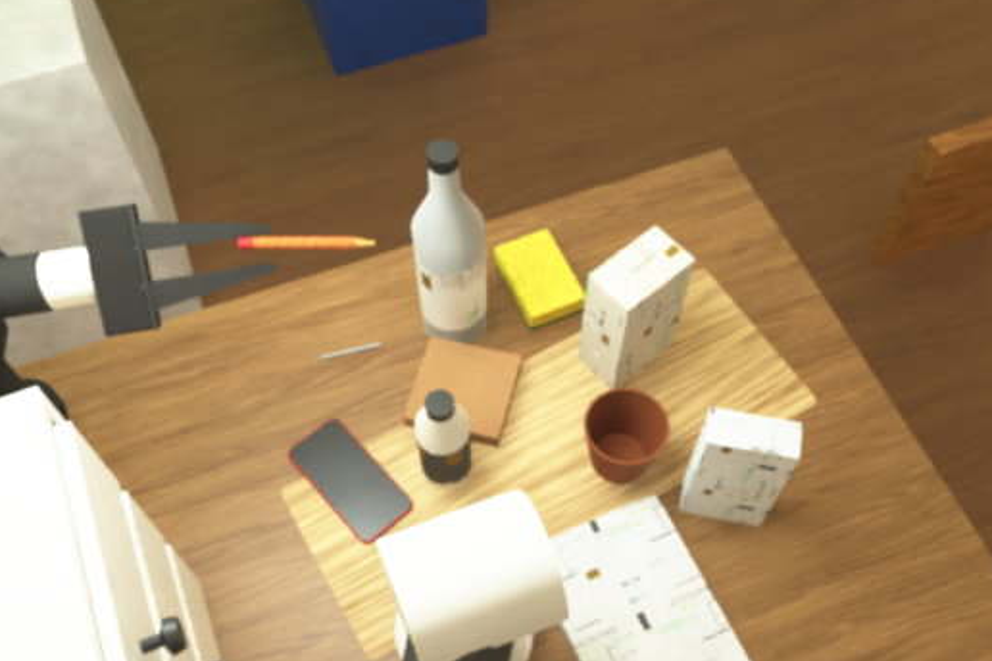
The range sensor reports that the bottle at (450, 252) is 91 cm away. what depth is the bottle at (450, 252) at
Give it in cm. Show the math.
Distance from the camera ≈ 91.0 cm (as stated)
No estimate is needed, so the answer is 91.0 cm.
